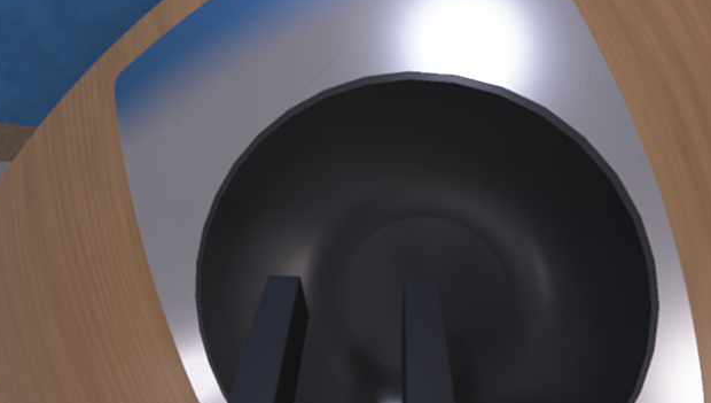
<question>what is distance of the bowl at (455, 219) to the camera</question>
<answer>16.9 cm</answer>
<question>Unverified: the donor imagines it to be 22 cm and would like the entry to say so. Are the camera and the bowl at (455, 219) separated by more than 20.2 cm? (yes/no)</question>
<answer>no</answer>
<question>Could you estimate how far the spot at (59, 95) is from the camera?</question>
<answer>64.5 cm</answer>
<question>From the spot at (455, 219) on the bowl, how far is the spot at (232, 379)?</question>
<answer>12.4 cm</answer>
